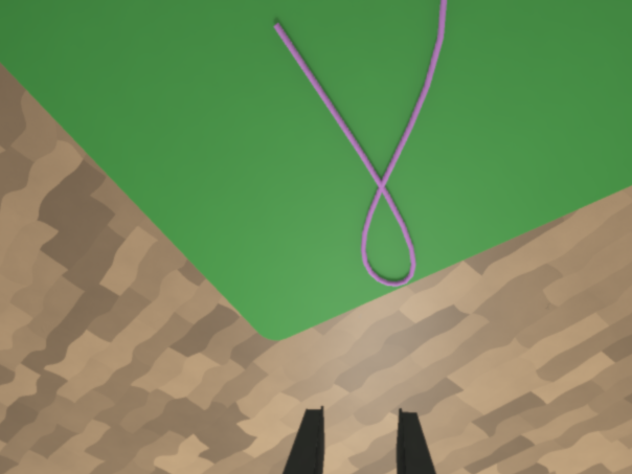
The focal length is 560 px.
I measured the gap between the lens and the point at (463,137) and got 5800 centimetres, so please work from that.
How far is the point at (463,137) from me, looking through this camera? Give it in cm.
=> About 32.1 centimetres, going by the photo. Is 5800 centimetres a typo?
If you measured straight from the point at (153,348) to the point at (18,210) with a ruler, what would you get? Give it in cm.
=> 14.3 centimetres
